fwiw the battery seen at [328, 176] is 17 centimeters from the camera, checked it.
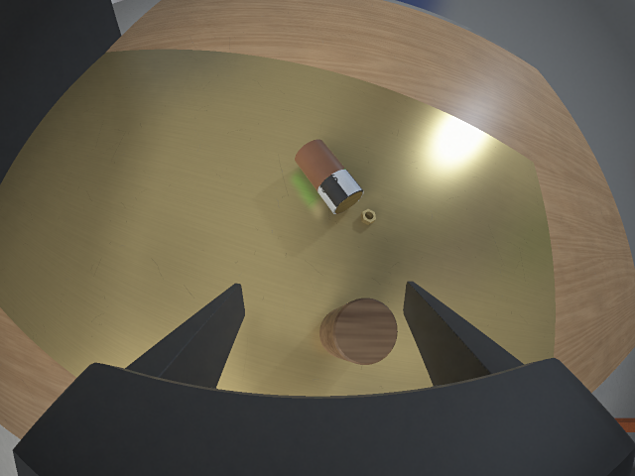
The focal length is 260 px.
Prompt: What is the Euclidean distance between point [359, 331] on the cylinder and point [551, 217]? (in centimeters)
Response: 30.6 centimeters

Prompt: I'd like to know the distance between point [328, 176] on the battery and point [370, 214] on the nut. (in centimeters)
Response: 4.4 centimeters

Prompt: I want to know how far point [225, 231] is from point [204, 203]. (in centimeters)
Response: 2.8 centimeters

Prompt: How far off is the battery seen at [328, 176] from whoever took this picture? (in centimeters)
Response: 17 centimeters

